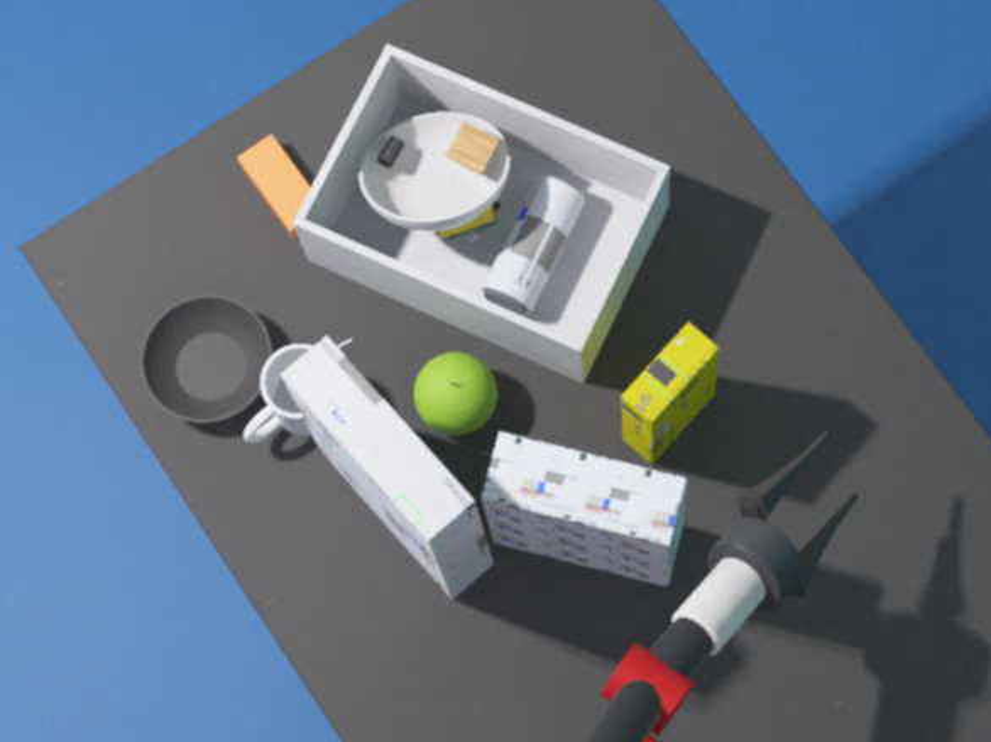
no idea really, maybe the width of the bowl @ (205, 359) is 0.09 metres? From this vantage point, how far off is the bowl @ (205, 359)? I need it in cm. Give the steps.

True span ≈ 11.7 cm
Opposite edges: (144, 340), (260, 375)
Span in pixels = sqrt((260 - 144)^2 + (375 - 340)^2) = 121 px
Focal length ≈ 2610 px
Distance from the camera = focal length * true span / span in pixels = 2610 * 11.7 / 121 = 252.4 cm
